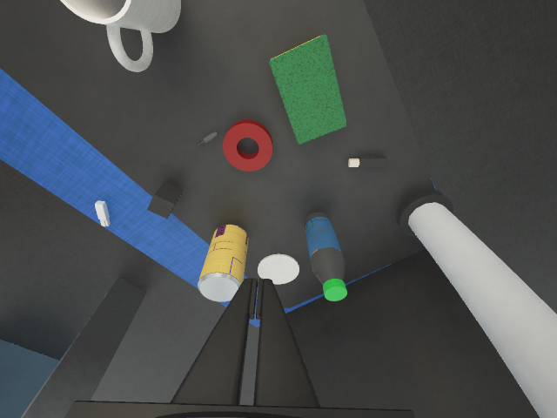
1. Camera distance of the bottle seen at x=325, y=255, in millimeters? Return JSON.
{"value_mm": 337}
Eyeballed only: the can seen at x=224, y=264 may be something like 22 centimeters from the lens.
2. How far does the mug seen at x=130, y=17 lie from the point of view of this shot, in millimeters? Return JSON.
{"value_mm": 195}
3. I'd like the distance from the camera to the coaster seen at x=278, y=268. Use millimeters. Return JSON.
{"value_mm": 501}
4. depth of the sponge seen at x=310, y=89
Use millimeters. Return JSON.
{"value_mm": 290}
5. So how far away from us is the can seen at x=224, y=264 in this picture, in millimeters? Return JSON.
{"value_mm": 353}
